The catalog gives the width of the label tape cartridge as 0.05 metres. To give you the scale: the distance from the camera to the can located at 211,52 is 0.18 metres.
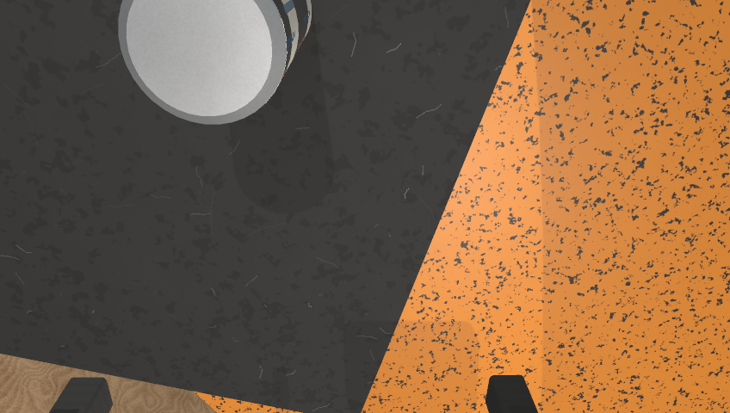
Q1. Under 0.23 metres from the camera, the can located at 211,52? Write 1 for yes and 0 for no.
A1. 1

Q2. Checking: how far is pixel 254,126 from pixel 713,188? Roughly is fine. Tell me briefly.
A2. Straight-line distance, pixel 254,126 to pixel 713,188: 0.33 metres.

